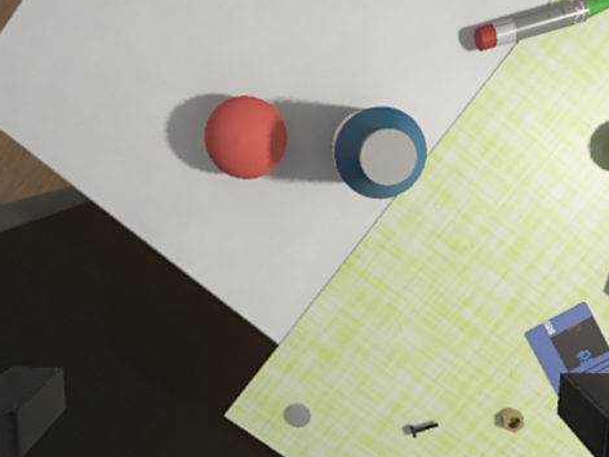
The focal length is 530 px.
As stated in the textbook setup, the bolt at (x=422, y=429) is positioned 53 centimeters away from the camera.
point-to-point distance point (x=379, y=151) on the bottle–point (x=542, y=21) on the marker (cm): 22
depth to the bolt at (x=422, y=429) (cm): 53
